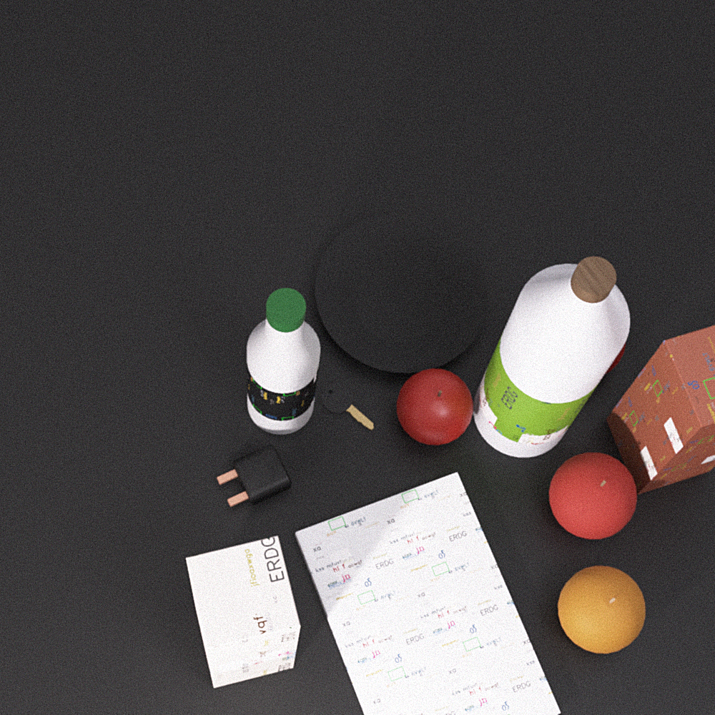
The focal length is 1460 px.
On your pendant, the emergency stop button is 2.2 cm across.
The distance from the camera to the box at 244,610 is 105.3 cm.
